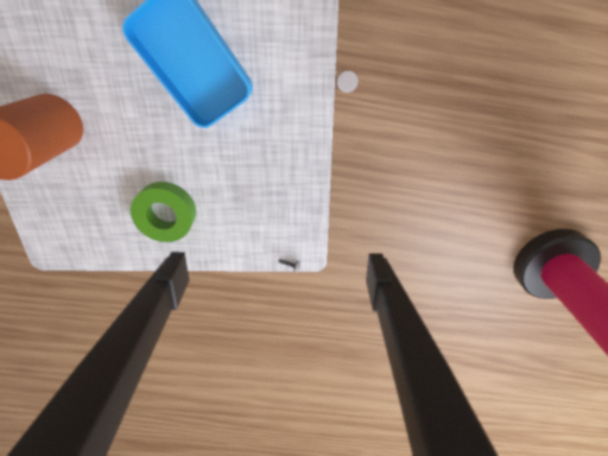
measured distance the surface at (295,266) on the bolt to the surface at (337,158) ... 137 mm.
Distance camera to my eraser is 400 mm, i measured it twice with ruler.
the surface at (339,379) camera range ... 558 mm.
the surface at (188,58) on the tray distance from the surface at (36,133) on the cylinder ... 140 mm.
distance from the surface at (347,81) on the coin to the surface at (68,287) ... 414 mm.
